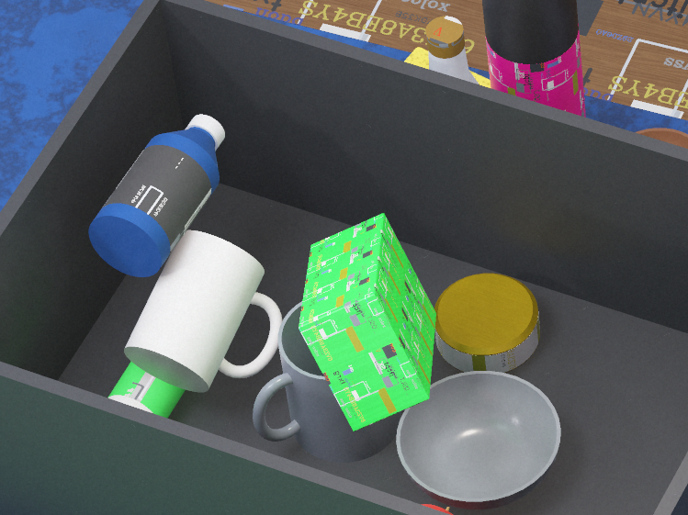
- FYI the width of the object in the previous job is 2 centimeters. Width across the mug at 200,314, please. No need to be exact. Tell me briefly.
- It measures about 11 centimeters.
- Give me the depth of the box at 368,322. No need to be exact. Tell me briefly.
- Close to 359 centimeters.
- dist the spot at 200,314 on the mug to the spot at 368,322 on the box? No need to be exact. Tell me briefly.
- roughly 24 centimeters
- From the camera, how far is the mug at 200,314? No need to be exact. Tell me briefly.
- Somewhere near 378 centimeters.
